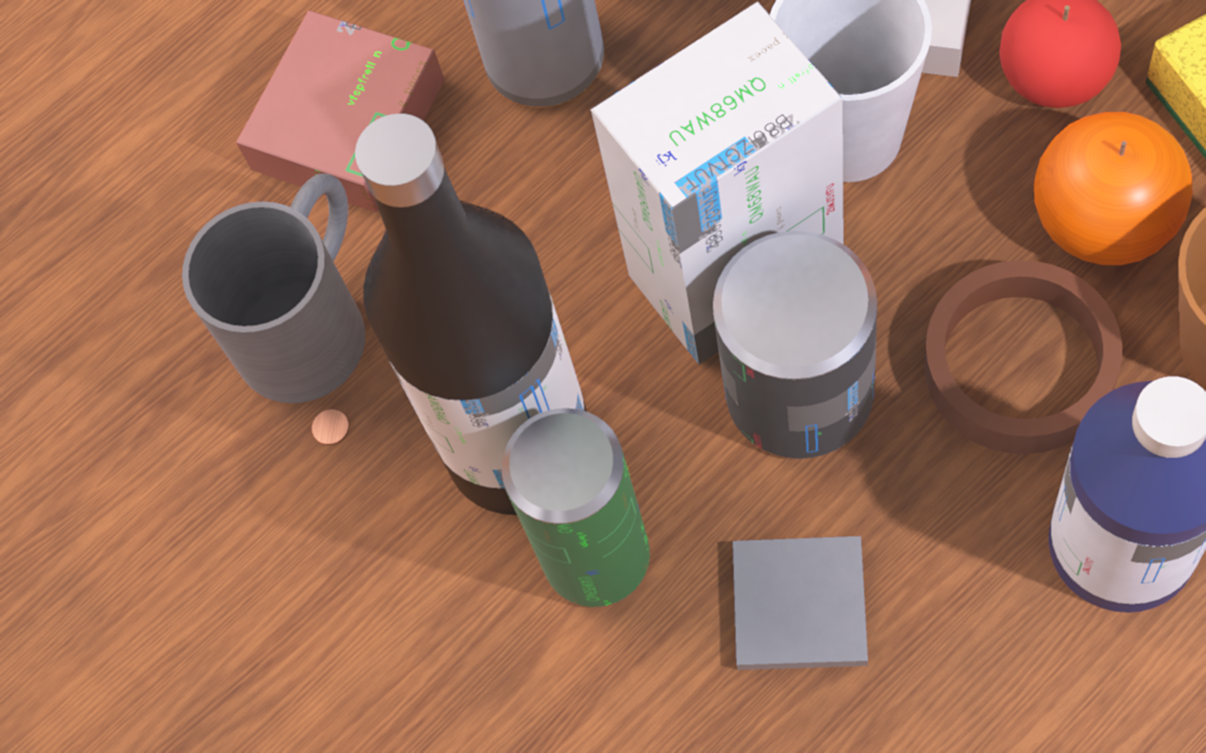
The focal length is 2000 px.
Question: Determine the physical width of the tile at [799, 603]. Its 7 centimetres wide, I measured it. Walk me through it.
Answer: True size = 7.0 cm (from the question)
No estimate is needed, so the answer is 7.0 cm.
